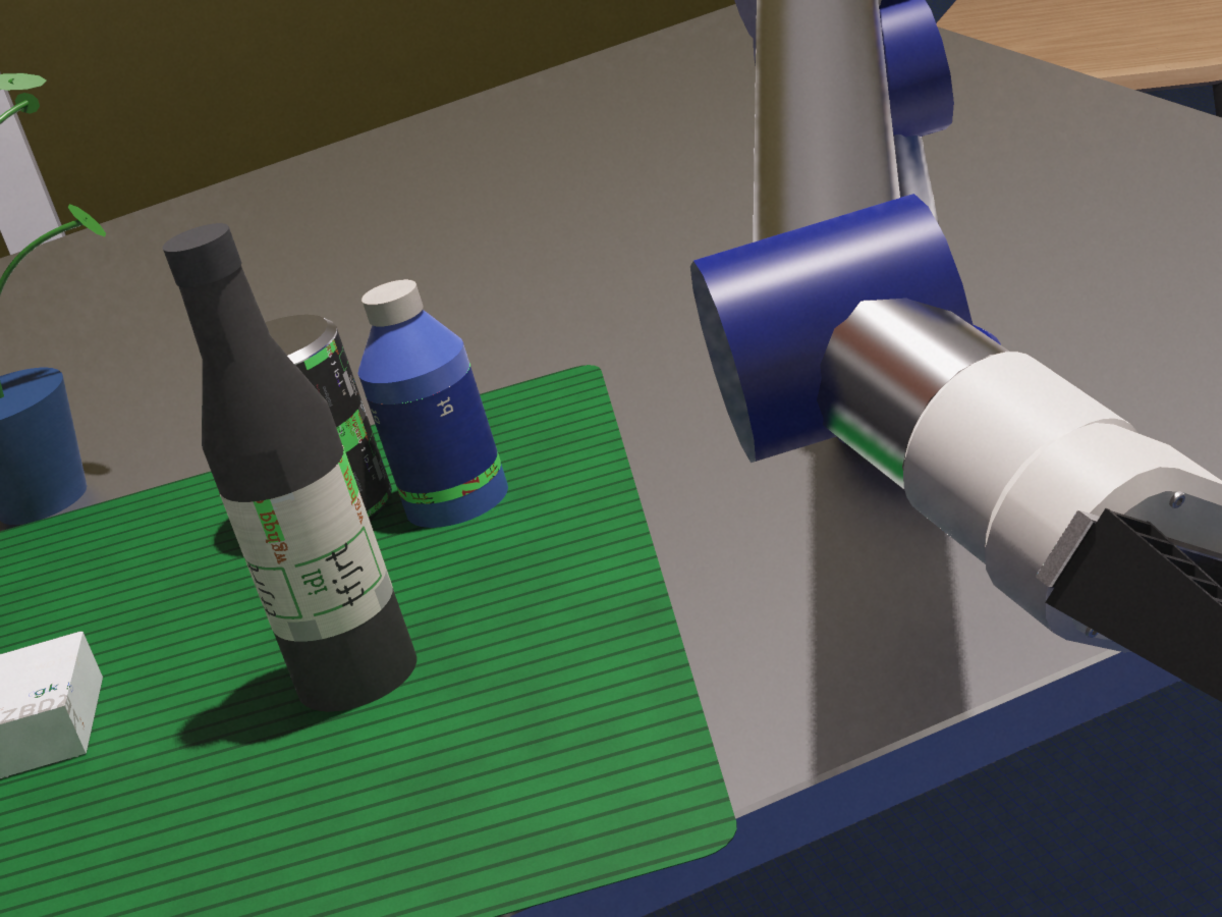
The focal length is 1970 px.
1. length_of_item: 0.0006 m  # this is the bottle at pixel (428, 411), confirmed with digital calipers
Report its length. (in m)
About 0.135 m, going by the photo. Is 0.0006 m a typo?
